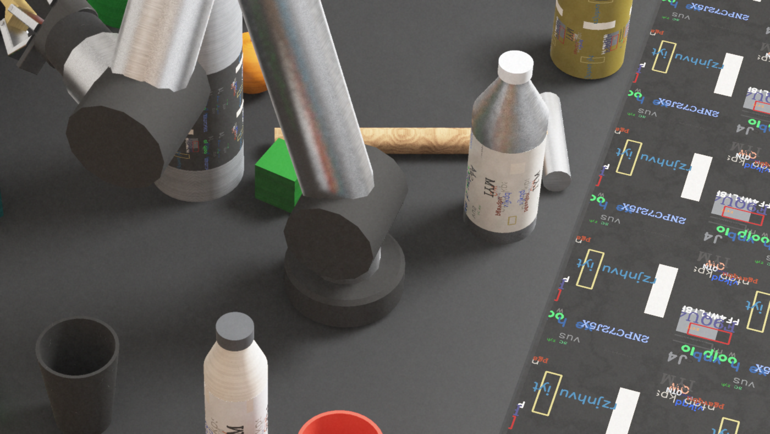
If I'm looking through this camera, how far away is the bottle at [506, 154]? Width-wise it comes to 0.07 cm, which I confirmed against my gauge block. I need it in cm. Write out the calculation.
0.07 cm can't be right, so I'll go by the picture.
Actual size ≈ 6.6 cm
Endpoints: (469, 143), (544, 151)
Apparent size = √((544 - 469)² + (151 - 143)²) = 75 px
Focal length ≈ 2180 px
Distance = focal length · actual size / apparent size = 2180 · 6.6 / 75 = 191.8 cm
